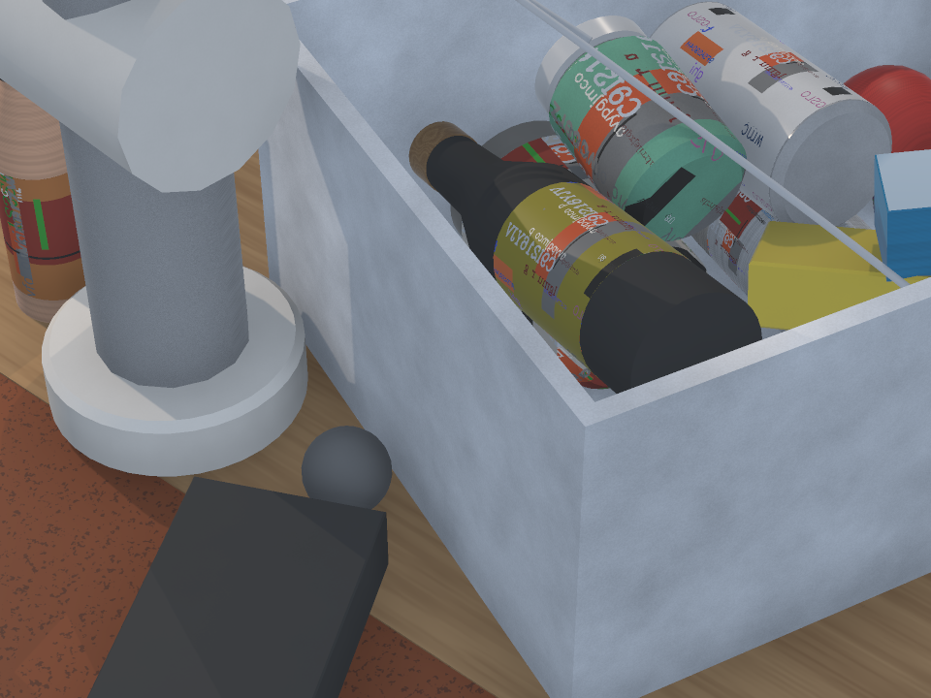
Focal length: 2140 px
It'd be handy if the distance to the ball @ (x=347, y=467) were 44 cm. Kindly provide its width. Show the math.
Distance ≈ 93.1 cm
Edge pixels: (303, 456), (391, 473)
Size in the image = √((391 - 303)² + (473 - 456)²) = 90 px
True size = distance × size in the image / focal length = 93.1 × 90 / 2140 = 3.9 cm
